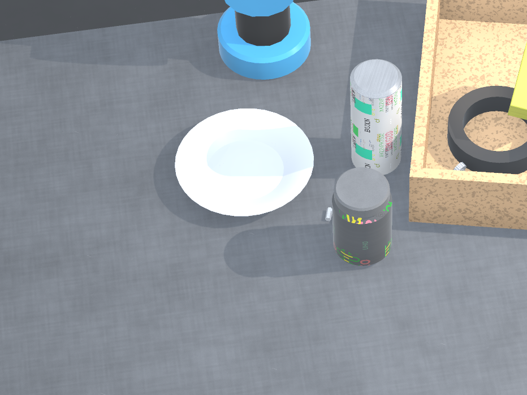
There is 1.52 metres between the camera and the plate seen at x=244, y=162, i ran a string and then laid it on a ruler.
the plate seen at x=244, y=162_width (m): 0.11
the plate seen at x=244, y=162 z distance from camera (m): 1.52
